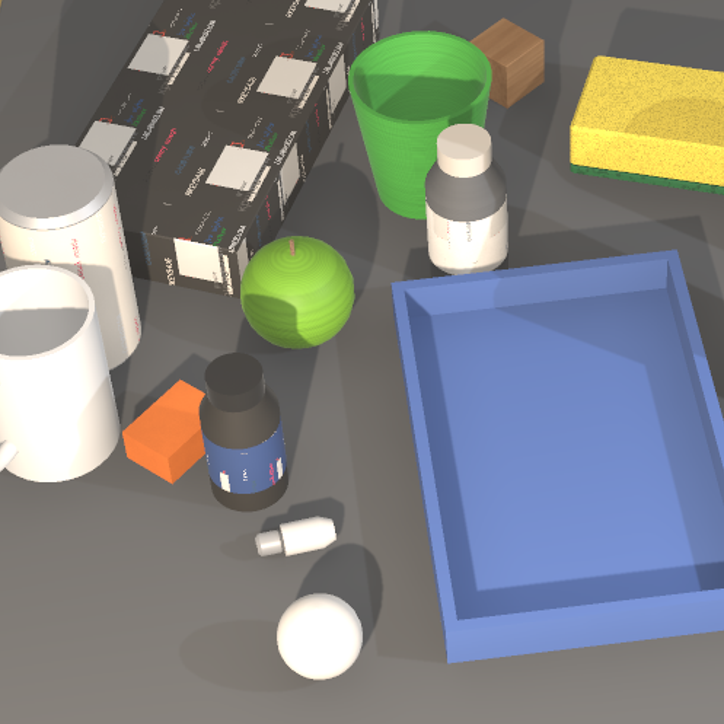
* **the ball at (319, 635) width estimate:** 4.2 cm
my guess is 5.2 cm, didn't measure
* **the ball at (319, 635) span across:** 4.2 cm
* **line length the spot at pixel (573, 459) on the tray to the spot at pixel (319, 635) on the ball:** 19.4 cm
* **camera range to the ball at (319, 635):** 118 cm
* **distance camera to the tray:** 129.3 cm
